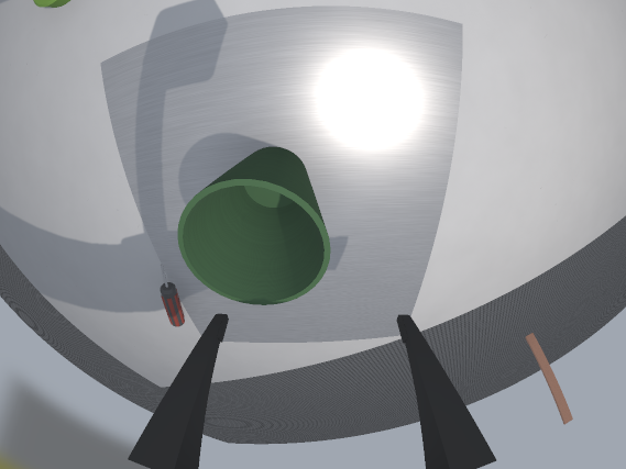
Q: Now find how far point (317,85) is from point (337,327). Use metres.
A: approx. 0.273m
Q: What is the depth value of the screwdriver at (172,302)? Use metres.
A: approx. 0.261m
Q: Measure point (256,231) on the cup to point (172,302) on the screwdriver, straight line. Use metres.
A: approx. 0.164m
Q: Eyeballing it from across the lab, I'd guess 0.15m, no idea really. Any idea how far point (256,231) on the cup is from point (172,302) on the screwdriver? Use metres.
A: approx. 0.164m
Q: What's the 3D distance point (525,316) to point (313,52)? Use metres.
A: approx. 2.376m
